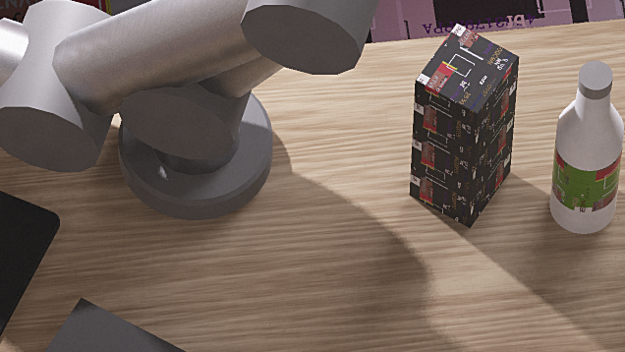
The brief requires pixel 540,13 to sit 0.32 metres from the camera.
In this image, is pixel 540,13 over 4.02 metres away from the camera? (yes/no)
yes

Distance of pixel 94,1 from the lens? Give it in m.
6.67

